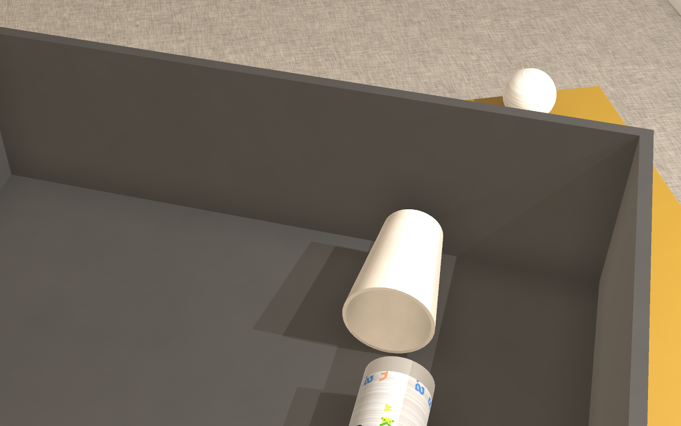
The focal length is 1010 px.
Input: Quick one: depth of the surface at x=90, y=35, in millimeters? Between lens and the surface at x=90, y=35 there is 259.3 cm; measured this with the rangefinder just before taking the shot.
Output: 2593mm.
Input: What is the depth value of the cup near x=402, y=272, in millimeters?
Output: 812mm.
